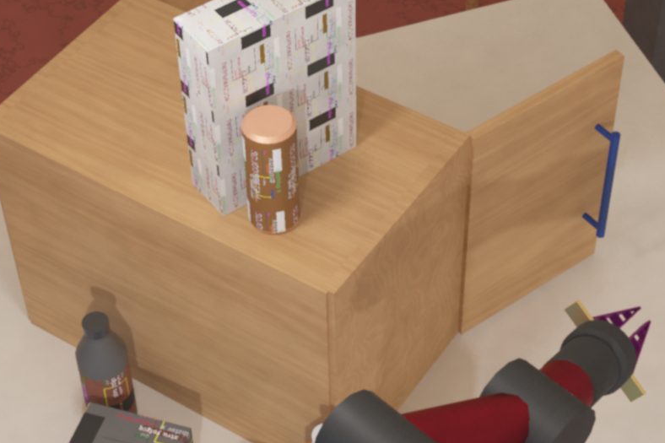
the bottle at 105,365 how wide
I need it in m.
0.06 m
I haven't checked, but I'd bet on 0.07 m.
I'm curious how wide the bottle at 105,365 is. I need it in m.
0.06 m
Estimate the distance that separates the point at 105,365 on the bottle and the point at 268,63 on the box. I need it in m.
0.43 m
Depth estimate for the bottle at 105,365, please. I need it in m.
1.82 m
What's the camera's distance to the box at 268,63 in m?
1.58 m
